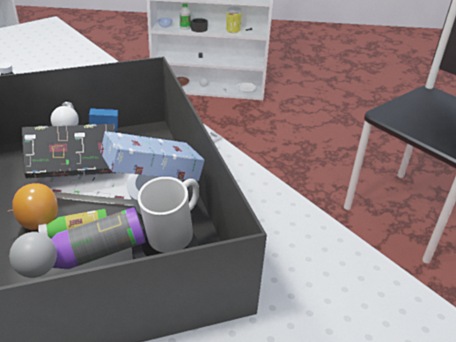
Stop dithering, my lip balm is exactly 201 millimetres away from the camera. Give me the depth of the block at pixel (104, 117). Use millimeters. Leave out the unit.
1017
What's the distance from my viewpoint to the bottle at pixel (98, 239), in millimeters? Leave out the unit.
761
